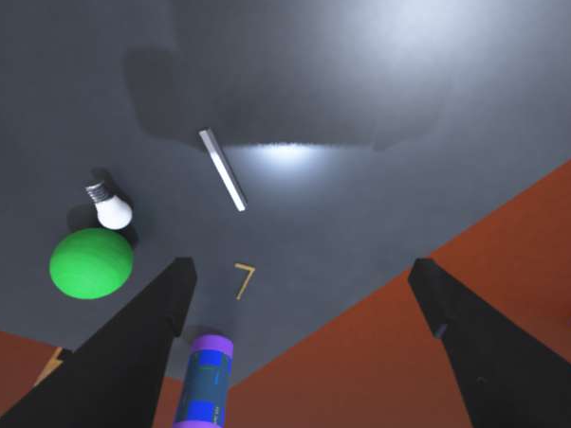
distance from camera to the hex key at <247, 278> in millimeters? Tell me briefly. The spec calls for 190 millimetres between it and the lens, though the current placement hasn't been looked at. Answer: Roughly 232 millimetres.
